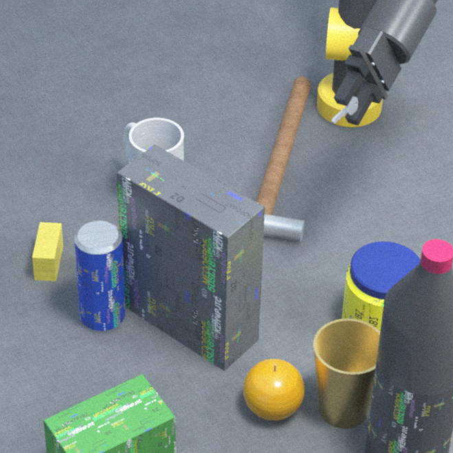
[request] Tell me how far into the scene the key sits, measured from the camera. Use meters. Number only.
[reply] 1.58
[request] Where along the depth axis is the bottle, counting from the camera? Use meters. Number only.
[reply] 1.42
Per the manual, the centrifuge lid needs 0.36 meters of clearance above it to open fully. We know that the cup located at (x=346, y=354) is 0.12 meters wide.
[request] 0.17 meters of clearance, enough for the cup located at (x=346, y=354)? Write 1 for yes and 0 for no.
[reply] 1
